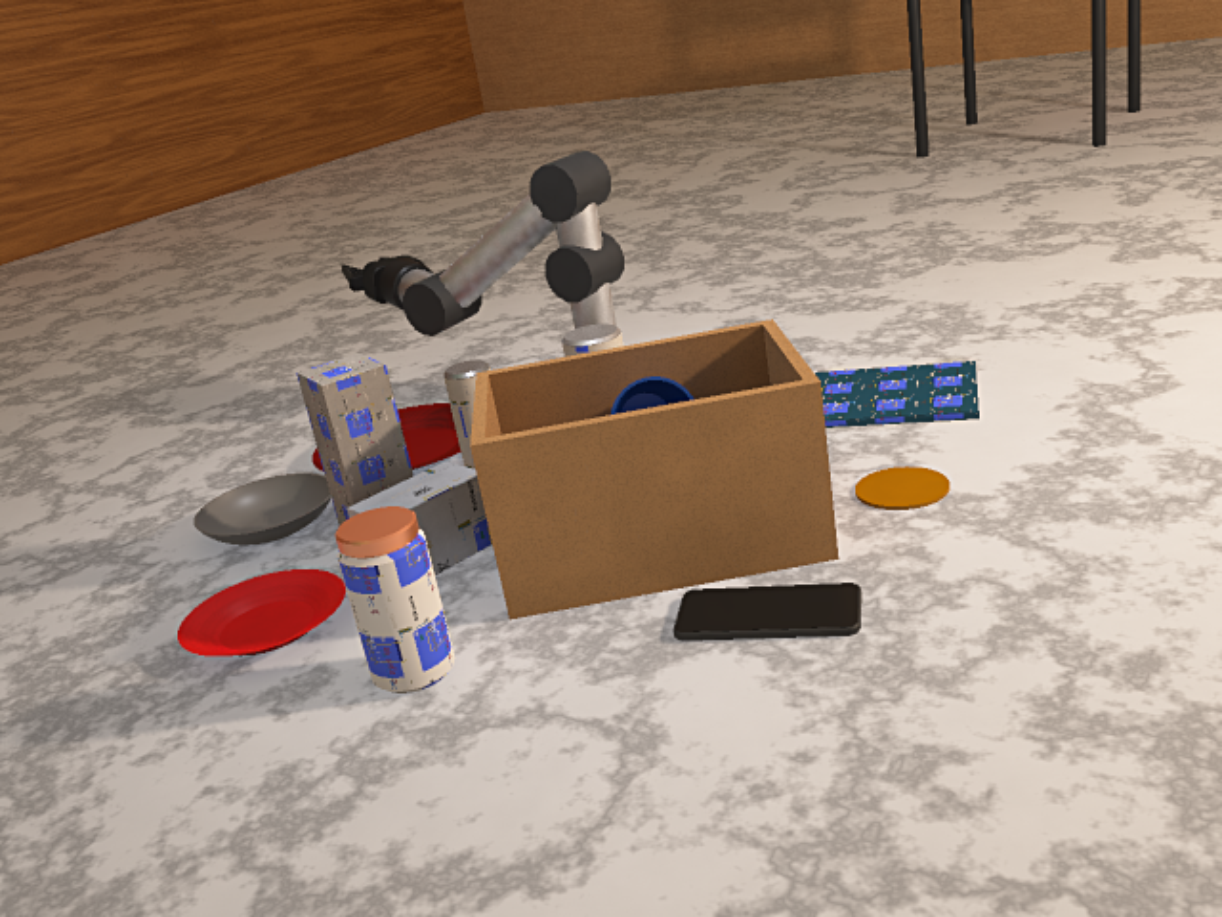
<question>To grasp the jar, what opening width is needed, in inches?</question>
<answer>Approximately 2.7 inches.</answer>
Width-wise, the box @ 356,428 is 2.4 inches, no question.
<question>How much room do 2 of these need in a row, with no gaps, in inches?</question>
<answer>That would be 4.8 inches.</answer>
